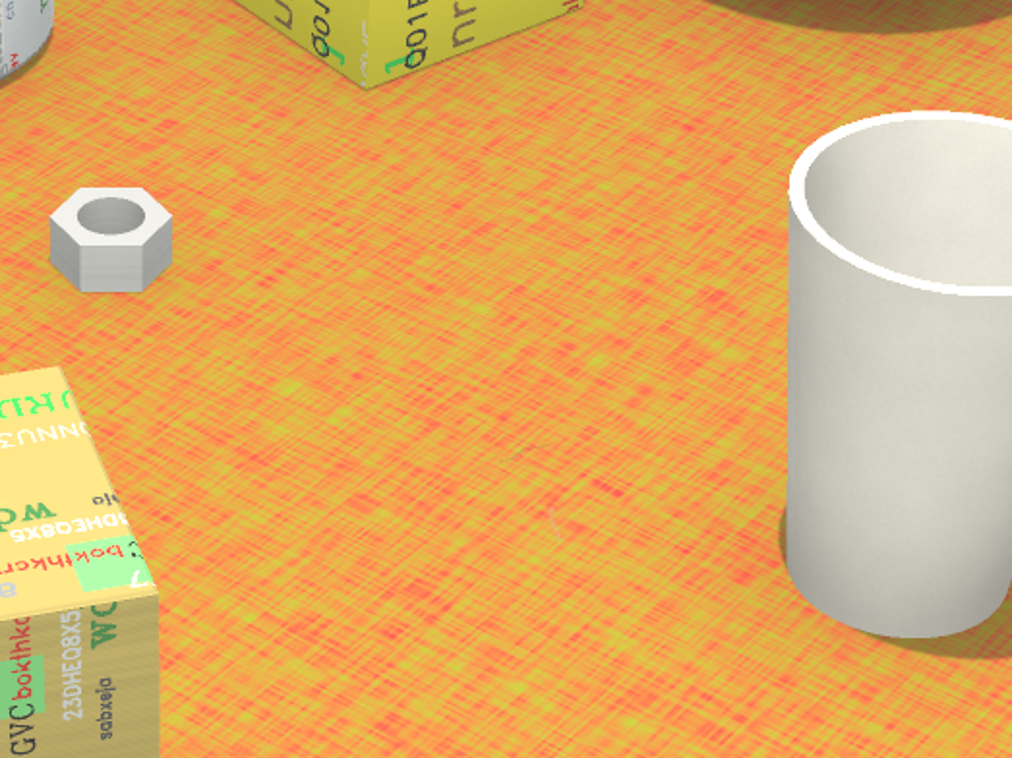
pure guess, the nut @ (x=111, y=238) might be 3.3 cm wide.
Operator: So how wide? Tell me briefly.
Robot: Approximately 2.9 cm.
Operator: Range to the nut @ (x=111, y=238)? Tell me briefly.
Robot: Estimated at 83.5 cm.
